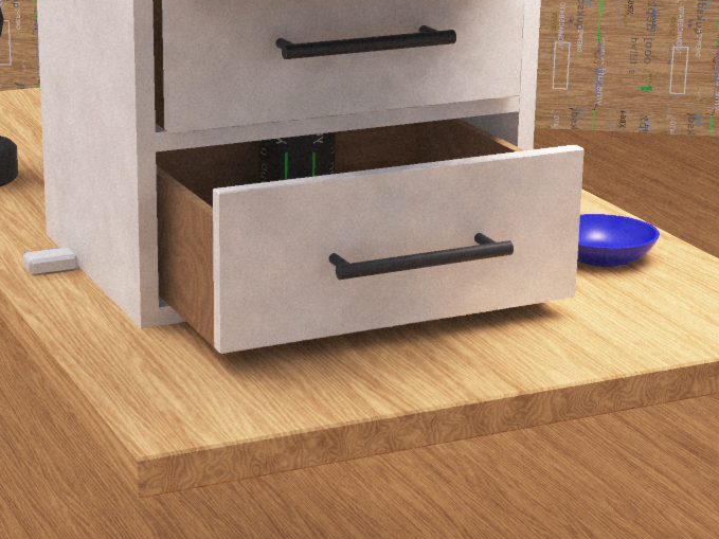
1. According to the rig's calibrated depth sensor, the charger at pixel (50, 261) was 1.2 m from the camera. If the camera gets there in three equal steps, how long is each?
0.4 m.
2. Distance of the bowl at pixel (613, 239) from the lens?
1.27 m.
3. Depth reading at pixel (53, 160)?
1.24 m.
